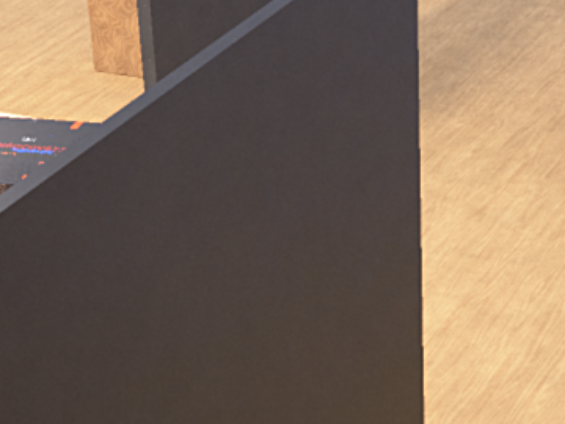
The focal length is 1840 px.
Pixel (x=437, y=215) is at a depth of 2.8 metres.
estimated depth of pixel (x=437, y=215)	2.8 metres
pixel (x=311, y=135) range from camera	1.6 metres
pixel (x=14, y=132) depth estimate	1.8 metres
